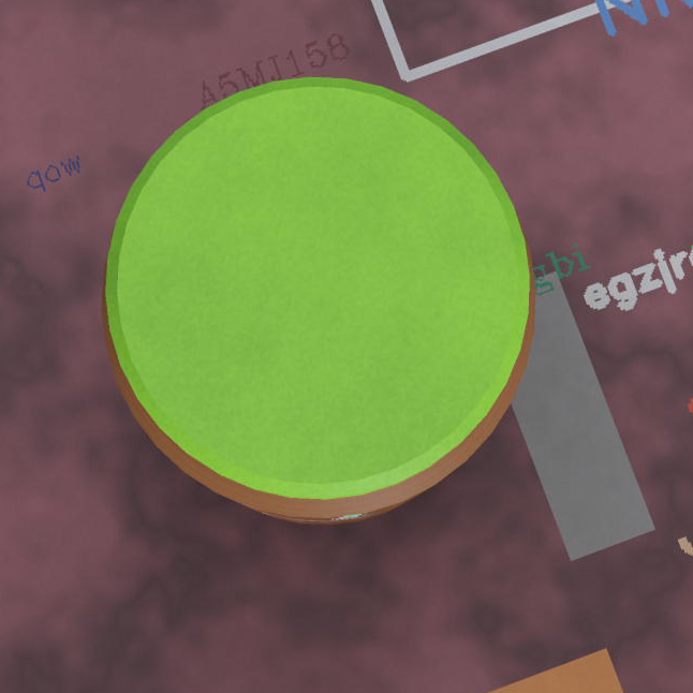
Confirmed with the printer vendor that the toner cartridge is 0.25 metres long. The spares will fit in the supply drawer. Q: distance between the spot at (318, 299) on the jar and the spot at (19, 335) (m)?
0.148

